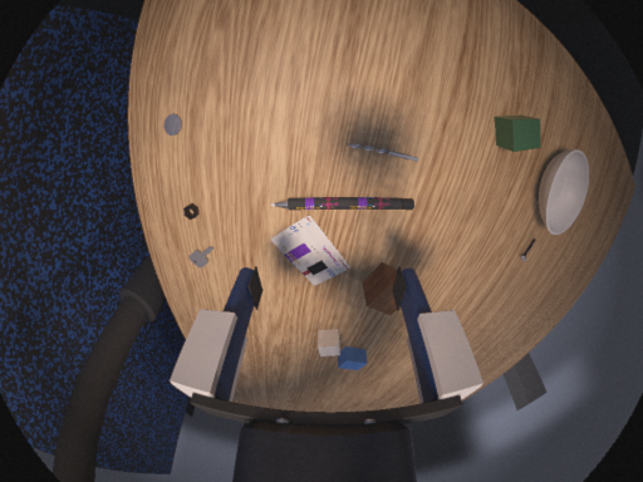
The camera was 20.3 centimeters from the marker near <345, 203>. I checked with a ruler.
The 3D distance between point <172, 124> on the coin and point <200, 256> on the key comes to 16 centimeters.
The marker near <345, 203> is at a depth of 20.3 centimeters.
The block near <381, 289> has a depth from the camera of 23.1 centimeters.
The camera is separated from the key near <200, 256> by 24.9 centimeters.
